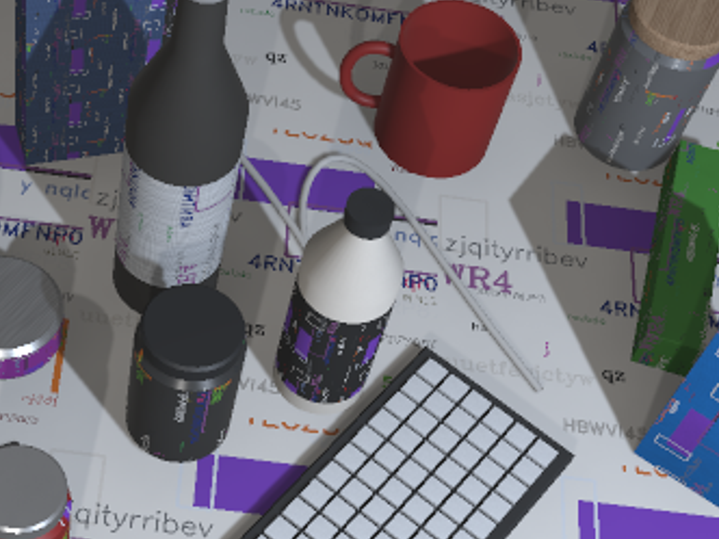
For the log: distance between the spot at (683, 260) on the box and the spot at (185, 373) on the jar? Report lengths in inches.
16.4

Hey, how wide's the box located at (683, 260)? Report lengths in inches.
1.8

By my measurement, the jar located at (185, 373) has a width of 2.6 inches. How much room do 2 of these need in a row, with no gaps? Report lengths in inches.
5.2

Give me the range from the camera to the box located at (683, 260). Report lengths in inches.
44.6

